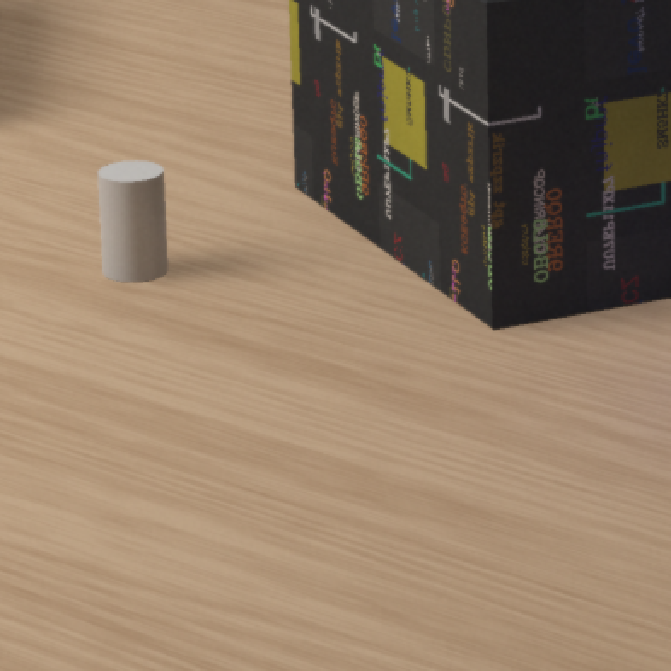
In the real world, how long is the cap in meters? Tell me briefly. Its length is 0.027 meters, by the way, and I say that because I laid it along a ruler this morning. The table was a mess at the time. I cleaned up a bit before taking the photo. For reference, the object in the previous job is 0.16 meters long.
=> 0.027 meters end to end.
